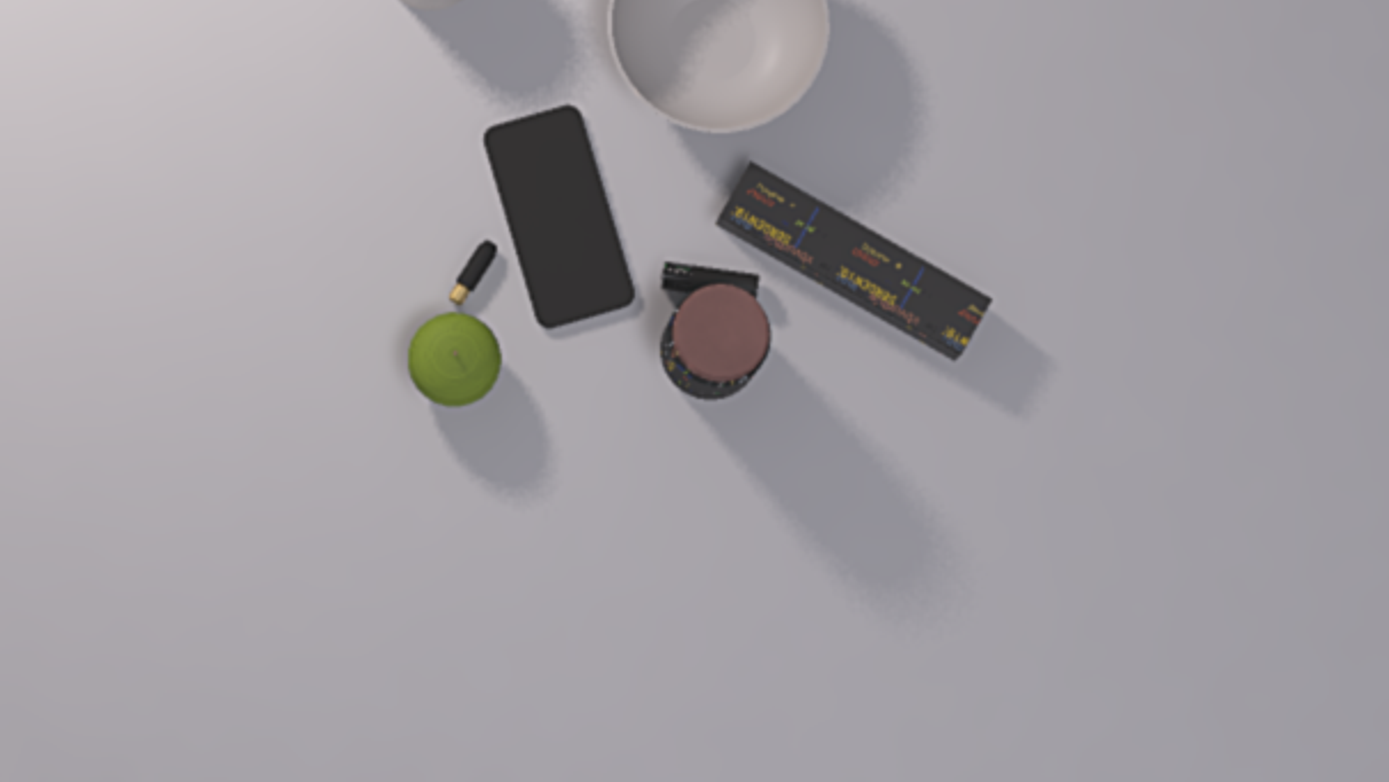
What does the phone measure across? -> around 0.08 m
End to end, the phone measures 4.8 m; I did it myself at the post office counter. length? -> 4.8 m can't be right. It looks like about 0.16 m.
